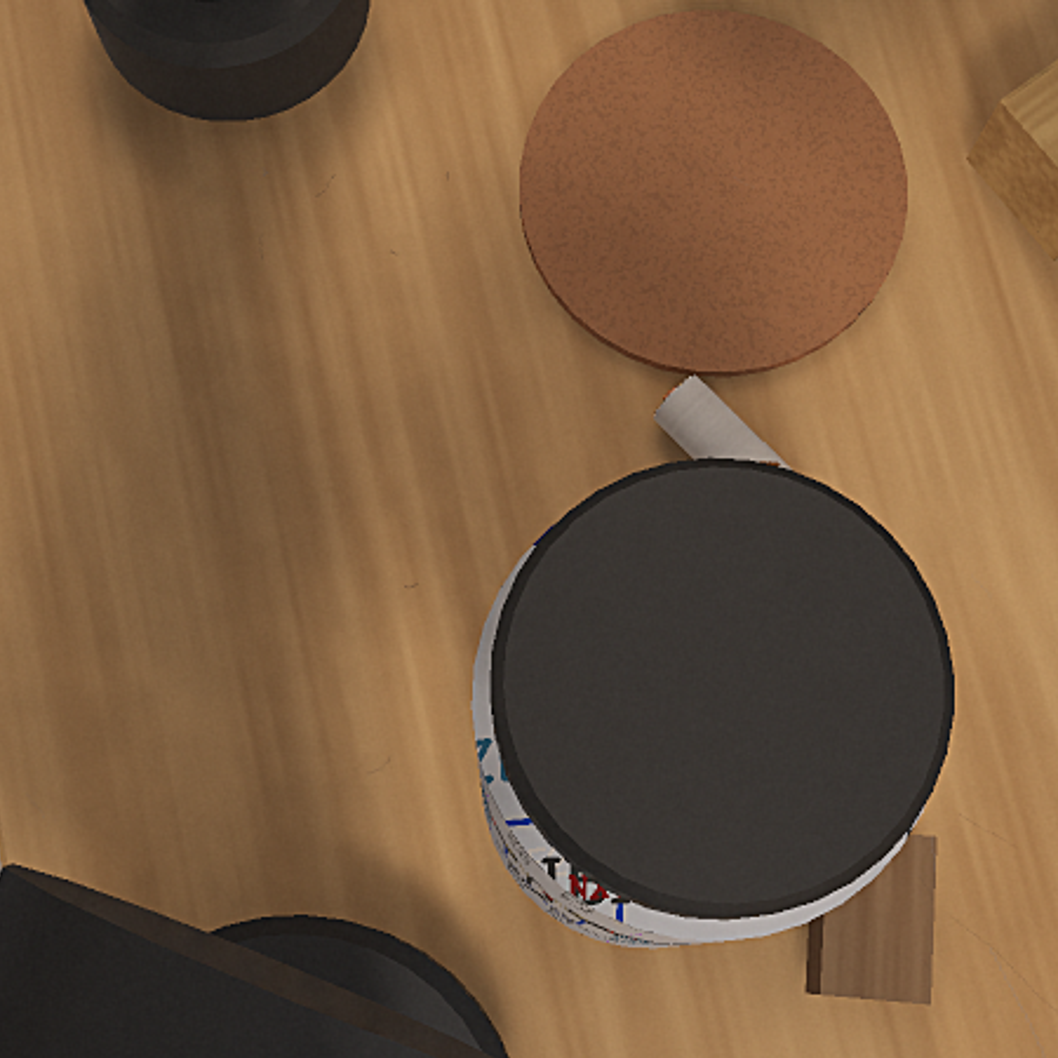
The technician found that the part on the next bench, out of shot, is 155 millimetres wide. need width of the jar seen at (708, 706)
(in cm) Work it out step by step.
Distance from the camera ≈ 26.8 cm
Opposite edges: (476, 727), (952, 671)
Size in pixels = √((952 - 476)² + (727 - 671)²) = 479 px
Focal length ≈ 1790 px
True size = distance from the camera × size in pixels / focal length = 26.8 × 479 / 1790 = 7.2 cm
